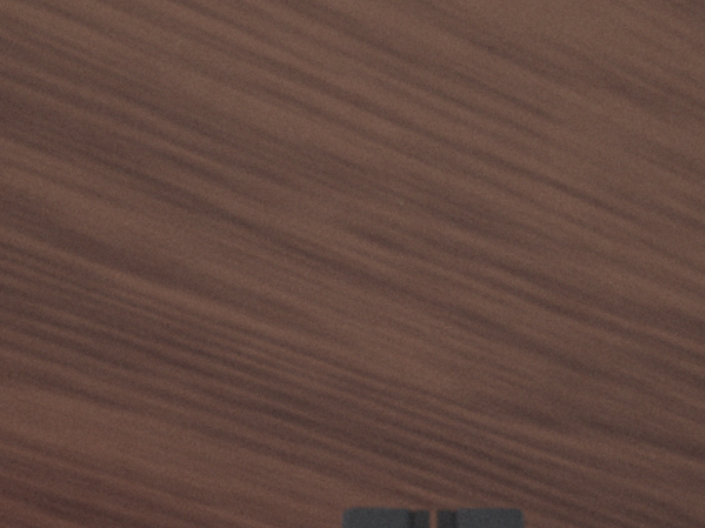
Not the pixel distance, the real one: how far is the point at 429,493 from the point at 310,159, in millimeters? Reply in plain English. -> Straight line: 184 mm.
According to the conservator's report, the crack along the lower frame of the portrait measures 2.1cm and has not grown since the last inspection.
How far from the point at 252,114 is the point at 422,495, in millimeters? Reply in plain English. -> I get 207 mm.
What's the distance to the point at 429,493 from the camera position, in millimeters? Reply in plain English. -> Close to 408 mm.
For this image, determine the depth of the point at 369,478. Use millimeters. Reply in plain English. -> Estimated at 405 mm.
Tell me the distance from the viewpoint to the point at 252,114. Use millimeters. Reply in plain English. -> About 303 mm.
